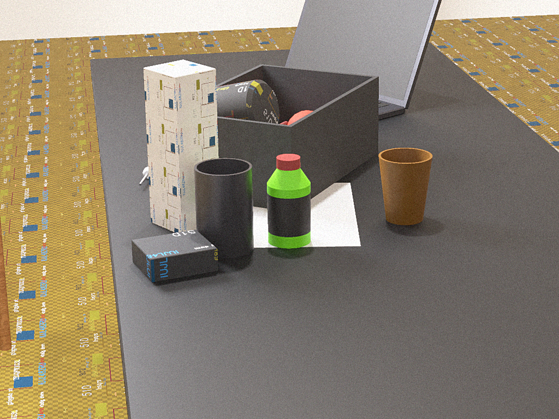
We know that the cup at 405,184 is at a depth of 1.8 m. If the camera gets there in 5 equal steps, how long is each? That would be 0.36 m.
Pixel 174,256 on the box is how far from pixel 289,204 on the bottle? 0.17 m
